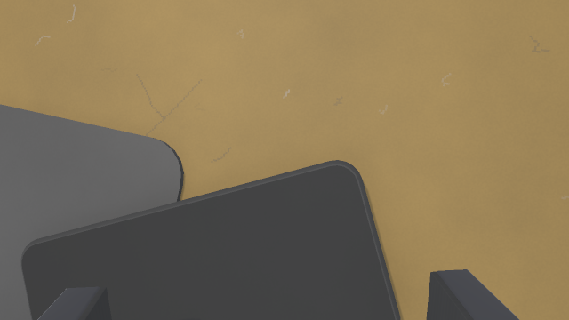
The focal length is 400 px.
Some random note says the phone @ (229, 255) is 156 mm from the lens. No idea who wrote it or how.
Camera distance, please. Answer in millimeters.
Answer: About 146 mm
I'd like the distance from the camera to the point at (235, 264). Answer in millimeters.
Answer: About 145 mm
